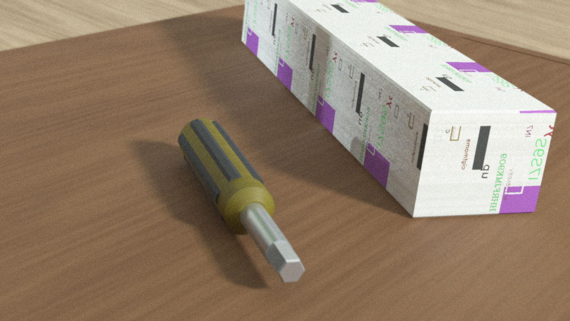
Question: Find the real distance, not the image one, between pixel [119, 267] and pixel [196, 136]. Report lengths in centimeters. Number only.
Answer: 6.8

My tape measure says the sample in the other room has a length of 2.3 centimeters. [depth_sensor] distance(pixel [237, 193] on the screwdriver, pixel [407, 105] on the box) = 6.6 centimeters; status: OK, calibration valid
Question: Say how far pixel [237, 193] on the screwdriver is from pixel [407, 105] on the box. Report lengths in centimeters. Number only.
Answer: 6.6

